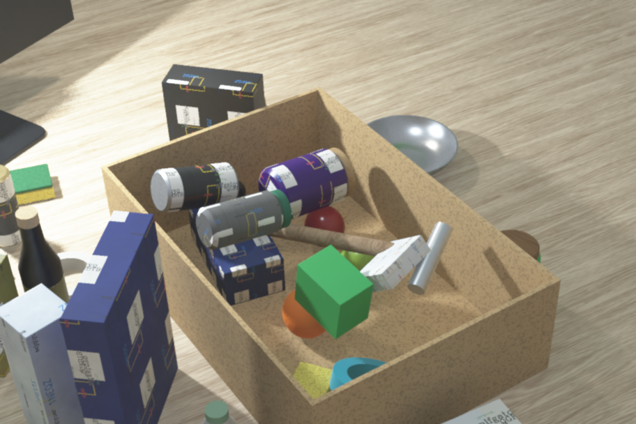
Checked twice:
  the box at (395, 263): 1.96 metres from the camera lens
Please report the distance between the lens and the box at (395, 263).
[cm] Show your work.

Distance = 196.0 cm (given)
There's nothing to calculate: the depth is 196.0 cm.
